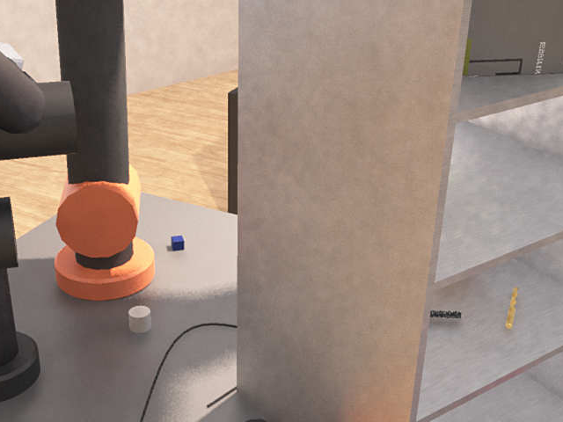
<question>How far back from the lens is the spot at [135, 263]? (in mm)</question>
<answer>1149 mm</answer>
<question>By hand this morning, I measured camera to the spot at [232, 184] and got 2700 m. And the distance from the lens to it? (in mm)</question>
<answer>That 2700 m doesn't fit this picture. I'd estimate 2737 mm.</answer>
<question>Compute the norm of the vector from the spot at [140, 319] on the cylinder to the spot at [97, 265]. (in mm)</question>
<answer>124 mm</answer>
